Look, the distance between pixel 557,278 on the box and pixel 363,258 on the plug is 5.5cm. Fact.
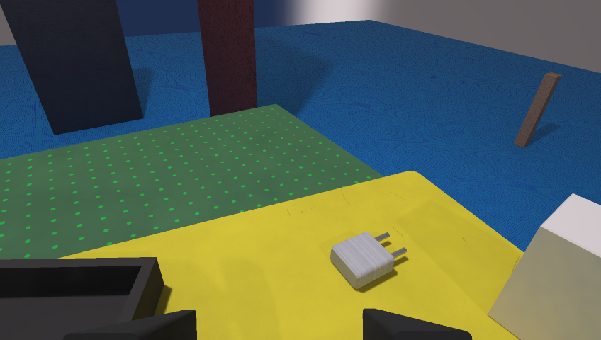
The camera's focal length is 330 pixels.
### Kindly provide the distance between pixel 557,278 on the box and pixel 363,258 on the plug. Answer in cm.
5.5cm

